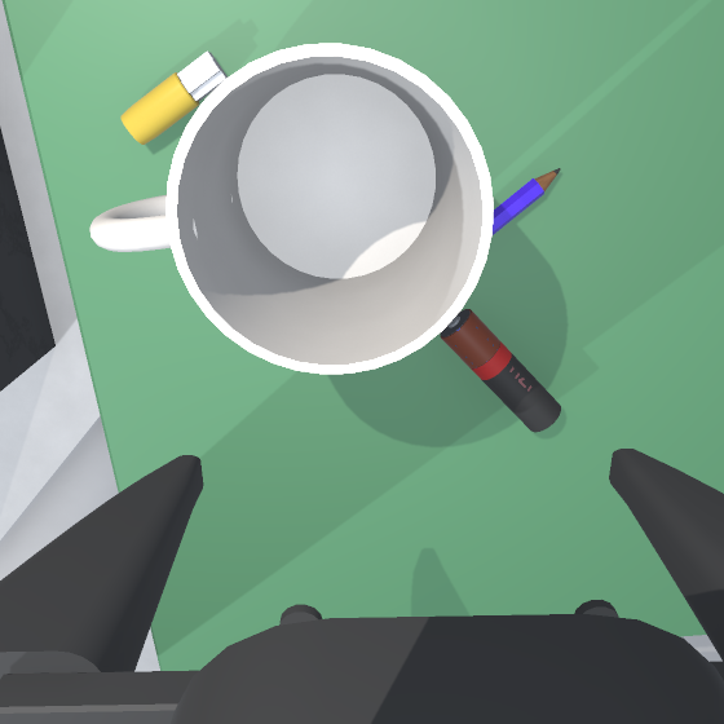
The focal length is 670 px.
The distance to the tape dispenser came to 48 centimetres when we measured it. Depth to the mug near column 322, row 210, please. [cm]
28.3 centimetres
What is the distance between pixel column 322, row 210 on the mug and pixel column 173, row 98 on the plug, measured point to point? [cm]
7.2 centimetres
